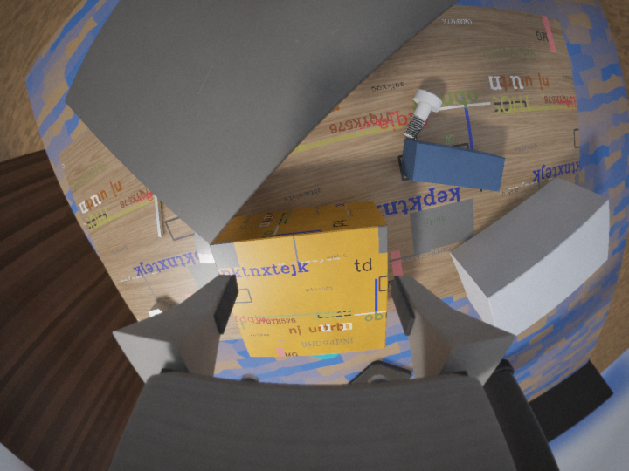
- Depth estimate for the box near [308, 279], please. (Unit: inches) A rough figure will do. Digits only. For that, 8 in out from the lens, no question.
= 8
